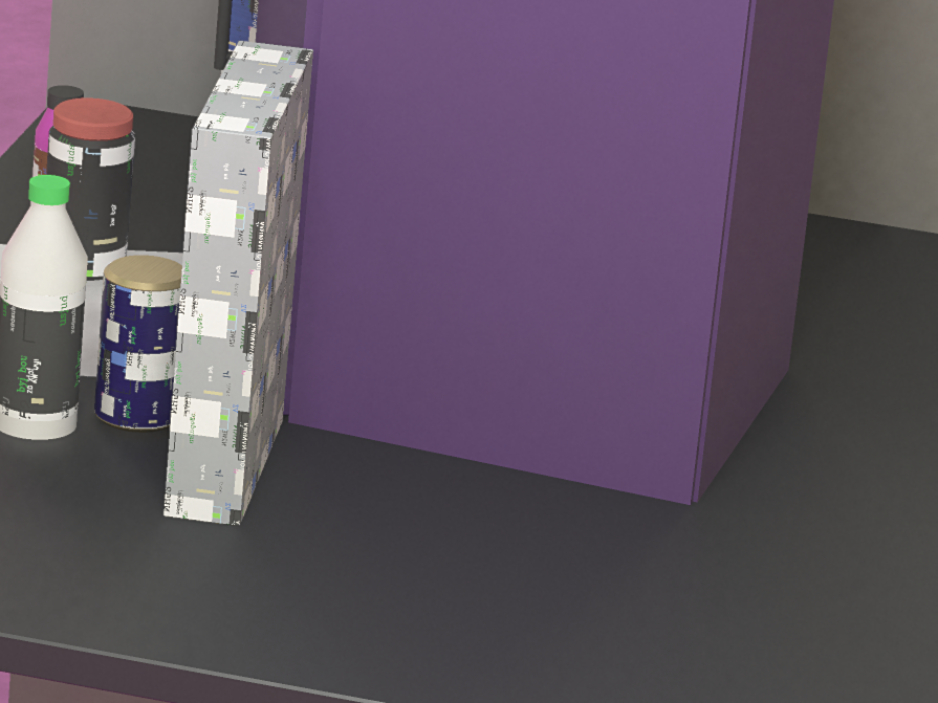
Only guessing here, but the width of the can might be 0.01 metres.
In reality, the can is 0.06 metres wide.
